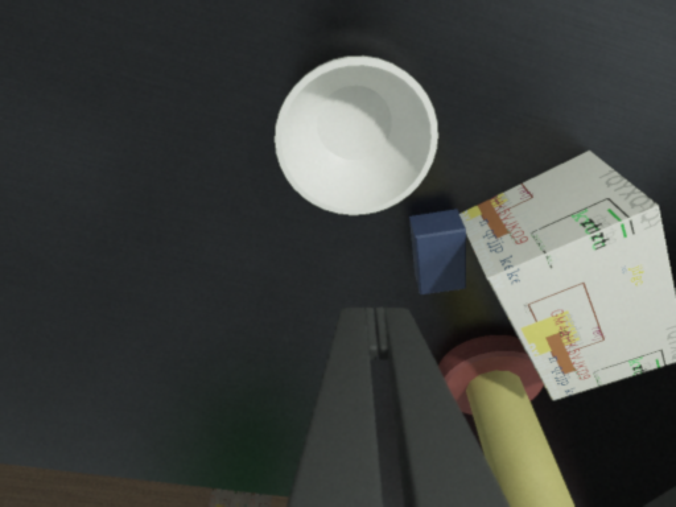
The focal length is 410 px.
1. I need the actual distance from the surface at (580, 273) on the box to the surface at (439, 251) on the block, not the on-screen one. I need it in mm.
79 millimeters
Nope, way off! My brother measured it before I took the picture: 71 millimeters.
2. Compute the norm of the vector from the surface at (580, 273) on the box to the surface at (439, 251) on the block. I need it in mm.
71 millimeters
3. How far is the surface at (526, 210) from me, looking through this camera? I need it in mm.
219 millimeters
